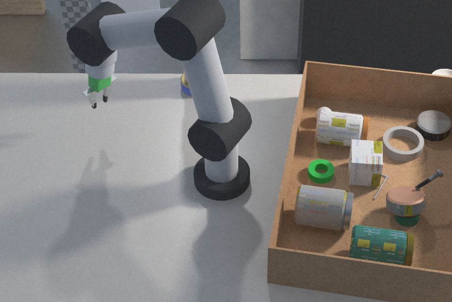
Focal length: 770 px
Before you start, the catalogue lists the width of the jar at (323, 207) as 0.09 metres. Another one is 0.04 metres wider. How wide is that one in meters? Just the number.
0.13
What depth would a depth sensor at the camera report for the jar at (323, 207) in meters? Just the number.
1.23
